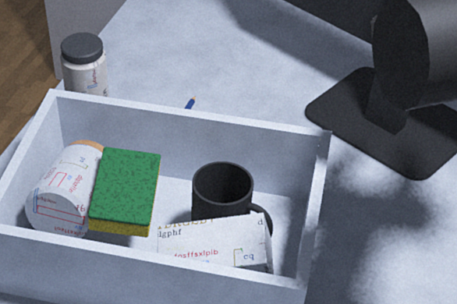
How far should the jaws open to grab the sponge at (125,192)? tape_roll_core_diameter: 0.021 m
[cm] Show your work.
Distance ≈ 89.5 cm
Edge pixels: (94, 186), (154, 196)
Size in pixels = √((154 − 94)² + (196 − 186)²) = 61 px
Focal length ≈ 740 px
Actual size = distance × size in pixels ÷ focal length = 89.5 × 61 ÷ 740 = 7.4 cm
